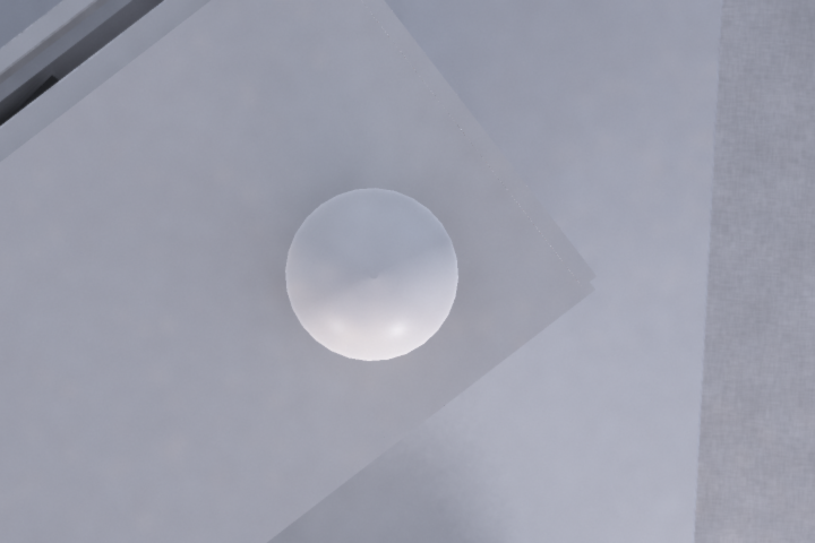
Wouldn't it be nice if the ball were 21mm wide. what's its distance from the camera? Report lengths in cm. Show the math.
True size: about 5.5 cm
Edge pixels: (311, 213), (432, 334)
Size in pixels = sqrt((432 - 311)^2 + (334 - 213)^2) = 171 px
Focal length: about 1480 px
Distance = focal length * true size / size in pixels = 1480 * 5.5 / 171 = 47.6 cm
